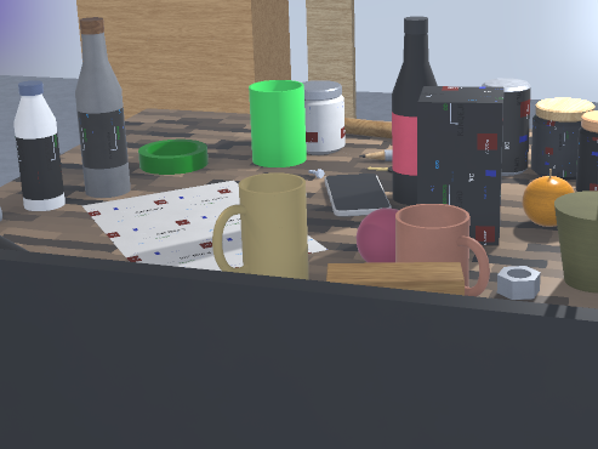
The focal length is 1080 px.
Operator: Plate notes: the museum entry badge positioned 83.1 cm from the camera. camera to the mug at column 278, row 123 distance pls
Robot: roughly 151.4 cm
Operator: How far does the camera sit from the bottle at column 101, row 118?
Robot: roughly 139.8 cm
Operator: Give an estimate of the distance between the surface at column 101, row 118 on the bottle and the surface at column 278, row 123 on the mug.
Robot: roughly 25.4 cm
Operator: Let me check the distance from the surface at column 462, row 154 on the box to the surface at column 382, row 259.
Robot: roughly 15.7 cm
